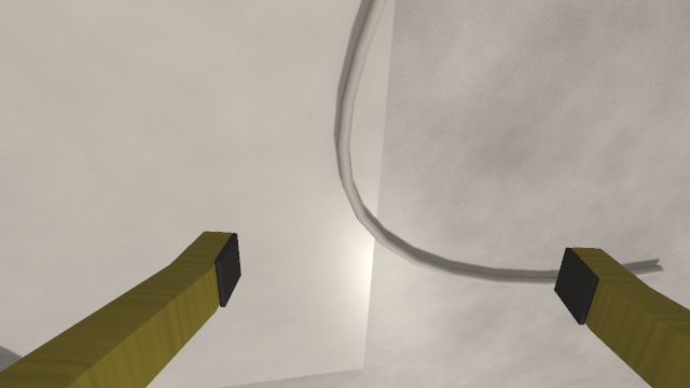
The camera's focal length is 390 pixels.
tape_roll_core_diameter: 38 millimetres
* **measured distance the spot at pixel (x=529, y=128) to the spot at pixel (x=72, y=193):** 214 millimetres
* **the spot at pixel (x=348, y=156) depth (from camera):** 178 millimetres
